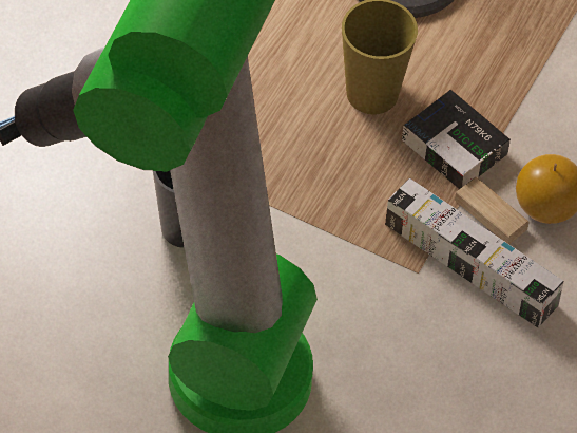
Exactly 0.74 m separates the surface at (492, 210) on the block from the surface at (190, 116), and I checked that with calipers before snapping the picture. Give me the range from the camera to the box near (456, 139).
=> It's 3.84 m away.
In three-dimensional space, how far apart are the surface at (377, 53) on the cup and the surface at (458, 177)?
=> Straight line: 0.2 m.
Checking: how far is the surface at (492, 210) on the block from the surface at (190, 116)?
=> 0.74 m
